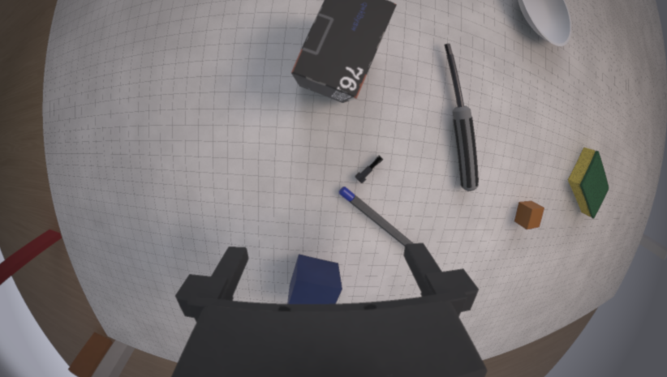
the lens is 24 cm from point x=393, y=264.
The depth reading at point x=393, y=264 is 24 cm.
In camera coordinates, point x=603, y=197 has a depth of 21.5 cm.
